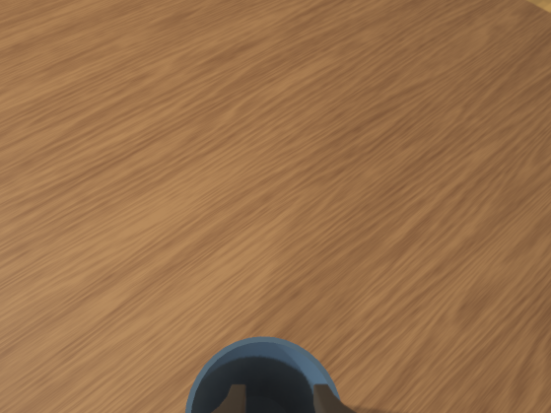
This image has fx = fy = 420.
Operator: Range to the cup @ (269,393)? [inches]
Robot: 11.8 in
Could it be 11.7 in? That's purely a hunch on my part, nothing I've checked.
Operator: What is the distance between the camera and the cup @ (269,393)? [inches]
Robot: 11.8 in
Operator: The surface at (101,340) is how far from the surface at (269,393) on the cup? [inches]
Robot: 5.5 in
